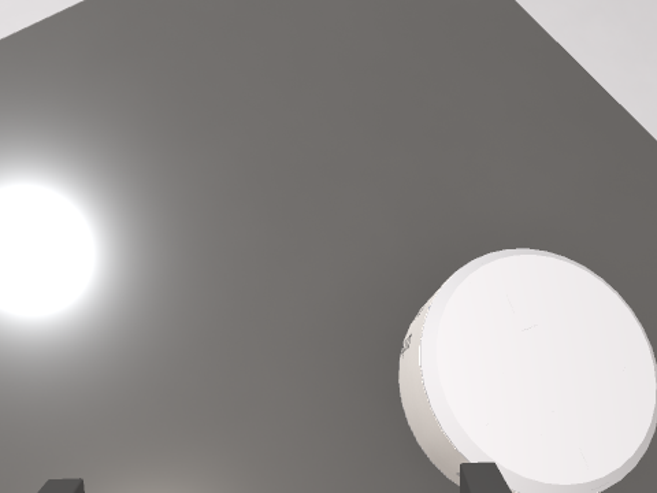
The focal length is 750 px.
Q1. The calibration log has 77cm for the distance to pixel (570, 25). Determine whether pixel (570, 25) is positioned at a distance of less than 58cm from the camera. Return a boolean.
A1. False

